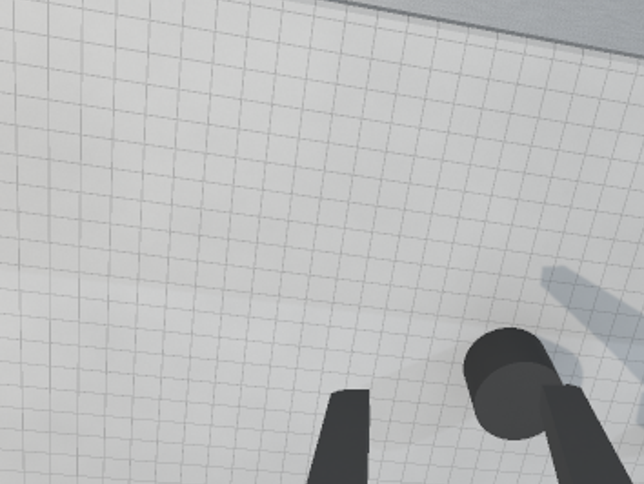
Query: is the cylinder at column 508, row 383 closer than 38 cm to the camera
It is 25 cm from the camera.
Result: Yes
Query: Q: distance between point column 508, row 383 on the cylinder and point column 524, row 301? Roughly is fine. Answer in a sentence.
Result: Going straight from point column 508, row 383 on the cylinder to point column 524, row 301 covers 3 cm.
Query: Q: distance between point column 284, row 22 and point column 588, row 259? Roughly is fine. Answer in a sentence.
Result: Between point column 284, row 22 and point column 588, row 259, the distance is 14 cm.
